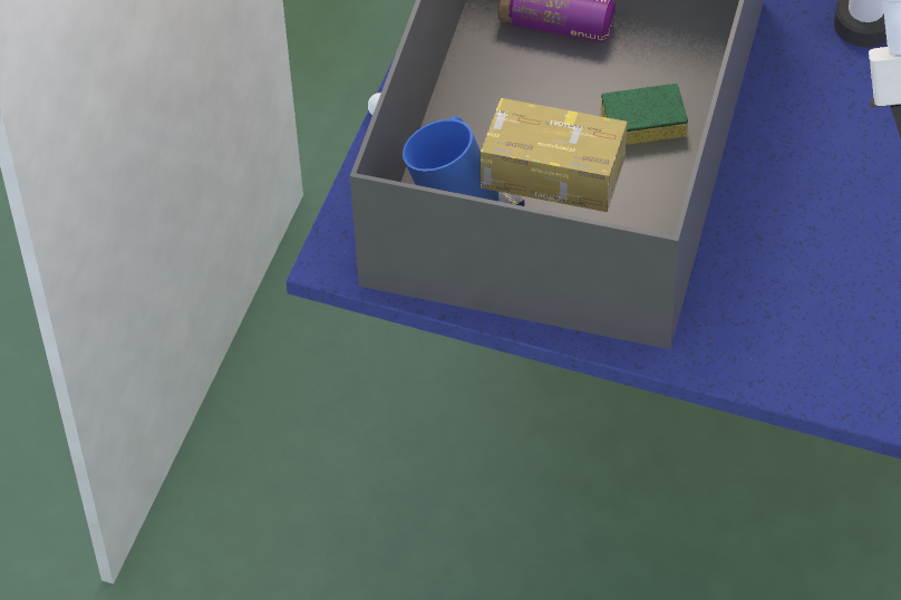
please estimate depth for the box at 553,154 Roughly 3.25 m.
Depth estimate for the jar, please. Roughly 3.6 m.
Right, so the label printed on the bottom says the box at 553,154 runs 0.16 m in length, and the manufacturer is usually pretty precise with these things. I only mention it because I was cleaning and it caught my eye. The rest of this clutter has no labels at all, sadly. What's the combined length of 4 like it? 0.64 m.
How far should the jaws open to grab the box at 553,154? Roughly 0.11 m.
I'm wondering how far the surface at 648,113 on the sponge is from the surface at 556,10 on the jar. Roughly 0.19 m.
